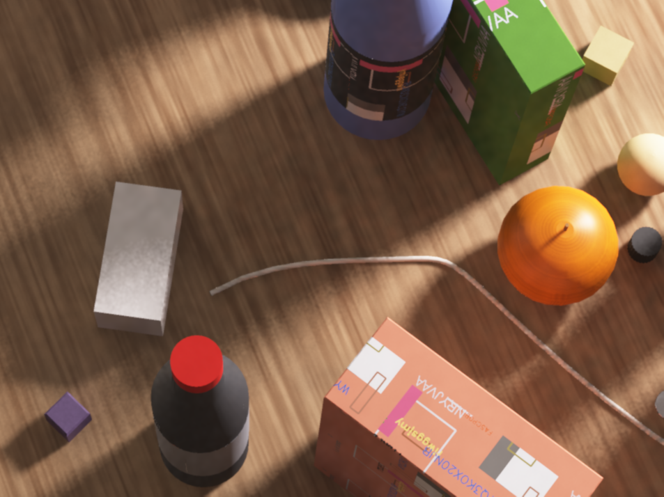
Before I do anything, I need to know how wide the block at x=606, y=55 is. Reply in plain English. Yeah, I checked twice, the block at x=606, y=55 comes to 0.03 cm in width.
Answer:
It looks closer to 0.03 m, so I'd double-check that 0.03 cm.
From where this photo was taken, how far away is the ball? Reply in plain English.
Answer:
1.52 m.
